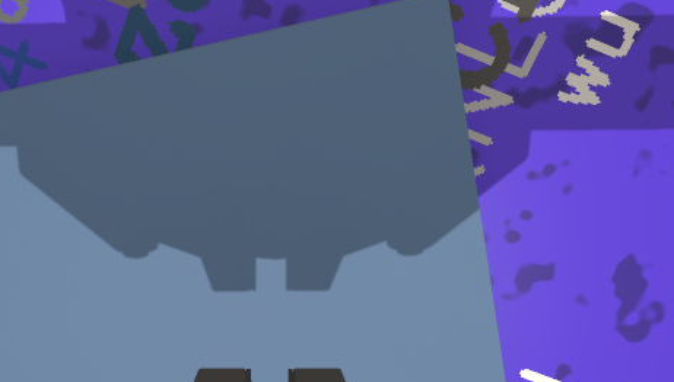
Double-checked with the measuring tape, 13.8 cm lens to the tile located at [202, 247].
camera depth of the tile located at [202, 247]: 13.8 cm.
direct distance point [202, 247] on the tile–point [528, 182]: 5.9 cm.
